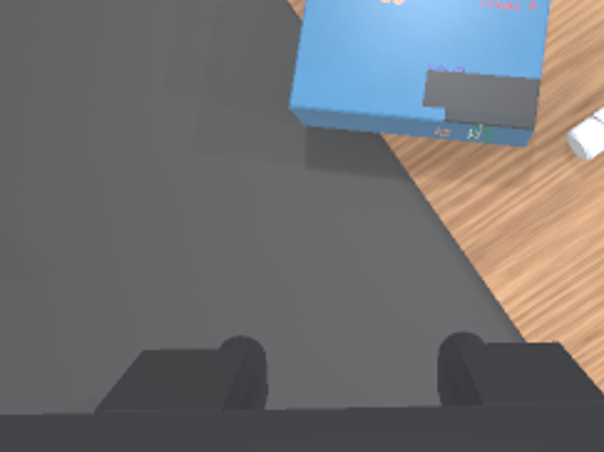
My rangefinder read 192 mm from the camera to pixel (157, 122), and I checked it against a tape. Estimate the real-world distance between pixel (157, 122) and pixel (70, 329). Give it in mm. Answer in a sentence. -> A straight line from pixel (157, 122) to pixel (70, 329) would be 72 mm long.
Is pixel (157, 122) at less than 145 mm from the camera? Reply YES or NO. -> NO
